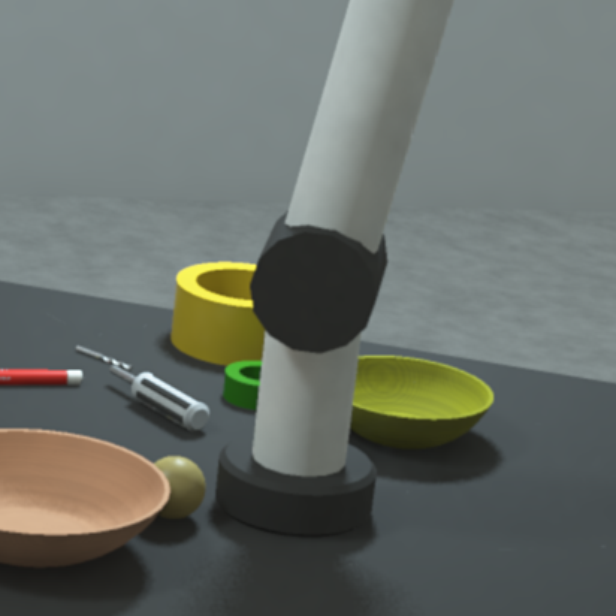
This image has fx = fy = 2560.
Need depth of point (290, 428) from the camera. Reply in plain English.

The distance from the camera to point (290, 428) is 5.3 ft.

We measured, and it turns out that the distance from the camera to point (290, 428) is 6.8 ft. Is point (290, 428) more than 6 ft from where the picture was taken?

Yes.

